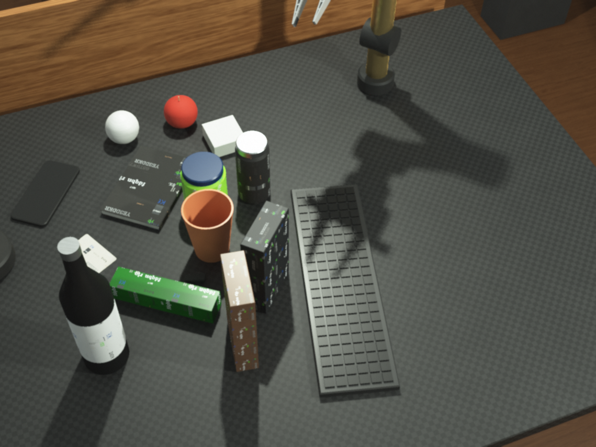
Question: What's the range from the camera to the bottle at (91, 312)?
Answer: 1.191 m

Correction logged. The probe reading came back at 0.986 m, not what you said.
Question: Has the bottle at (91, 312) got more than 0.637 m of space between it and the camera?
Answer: Yes

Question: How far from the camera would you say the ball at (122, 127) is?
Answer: 1.331 m

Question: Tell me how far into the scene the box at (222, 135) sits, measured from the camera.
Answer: 1.351 m

